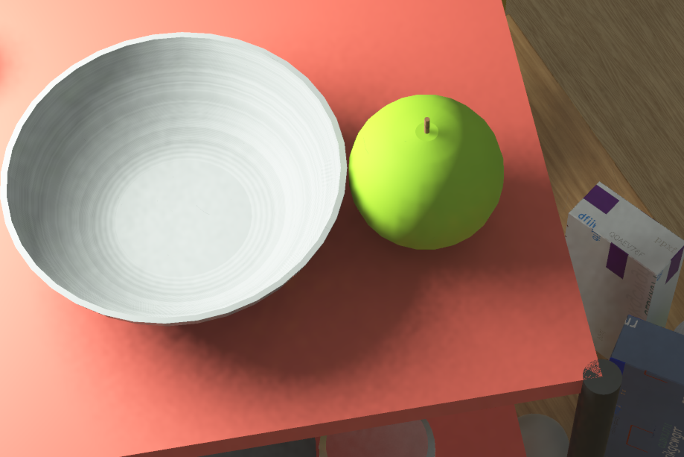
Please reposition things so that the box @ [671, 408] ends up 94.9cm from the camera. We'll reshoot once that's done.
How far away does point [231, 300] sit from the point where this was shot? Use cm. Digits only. 84
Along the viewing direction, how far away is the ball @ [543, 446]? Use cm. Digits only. 139.5
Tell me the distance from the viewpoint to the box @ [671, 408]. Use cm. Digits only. 130.7
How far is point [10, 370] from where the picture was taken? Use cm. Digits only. 84.4
